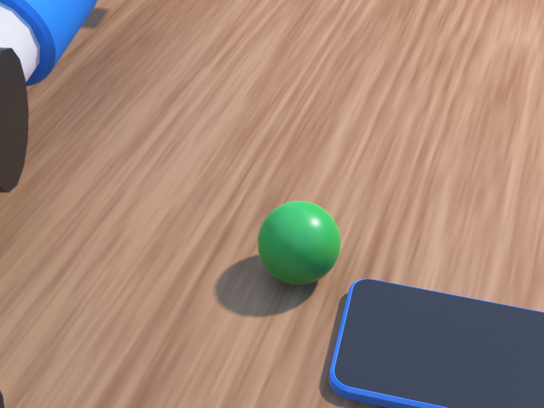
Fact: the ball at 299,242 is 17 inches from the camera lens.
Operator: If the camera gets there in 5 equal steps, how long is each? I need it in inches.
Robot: That comes to 3.4 inches.
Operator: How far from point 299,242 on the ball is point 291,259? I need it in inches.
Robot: 0.4 inches
